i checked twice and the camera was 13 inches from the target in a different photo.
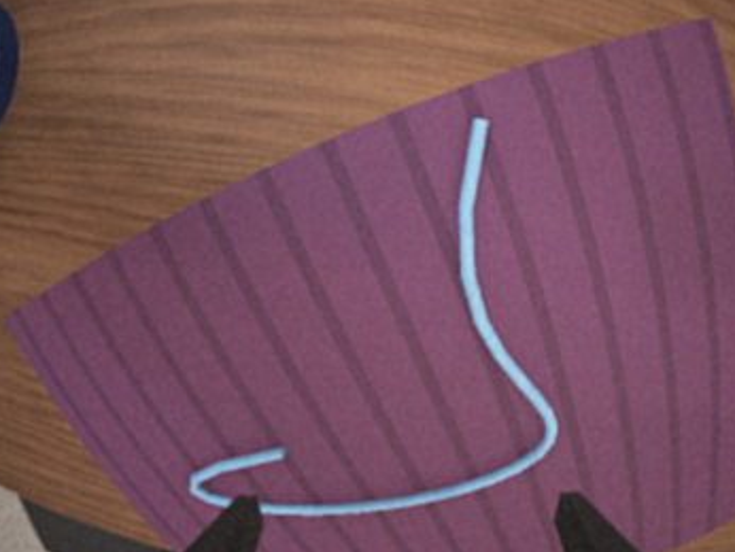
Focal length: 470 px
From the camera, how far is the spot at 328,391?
It's about 10 inches away.

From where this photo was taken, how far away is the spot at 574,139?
Maybe 7.9 inches.

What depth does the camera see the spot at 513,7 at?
7.2 inches, roughly.

